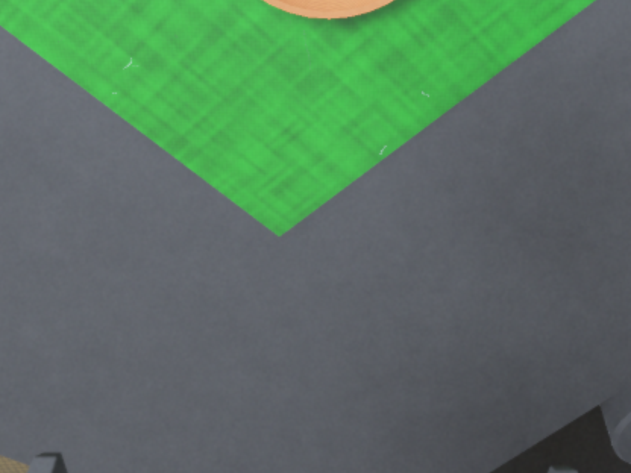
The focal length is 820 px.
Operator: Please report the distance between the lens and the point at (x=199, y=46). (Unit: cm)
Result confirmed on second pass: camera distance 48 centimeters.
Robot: 48 centimeters
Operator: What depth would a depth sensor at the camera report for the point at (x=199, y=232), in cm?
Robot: Around 57.9 centimeters
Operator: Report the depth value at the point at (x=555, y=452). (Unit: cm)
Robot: Around 98.8 centimeters
